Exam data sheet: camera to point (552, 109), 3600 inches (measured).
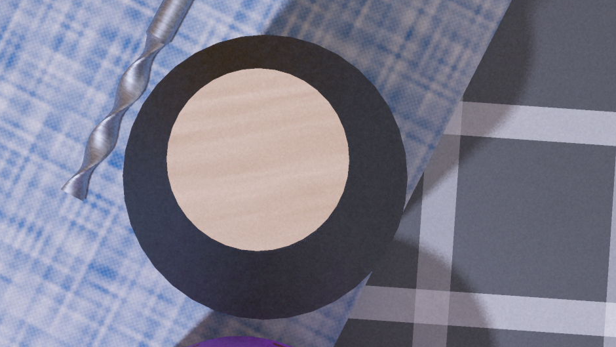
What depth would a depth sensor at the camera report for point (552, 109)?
It looks closer to 22 inches, so I'd double-check that 3600 inches.
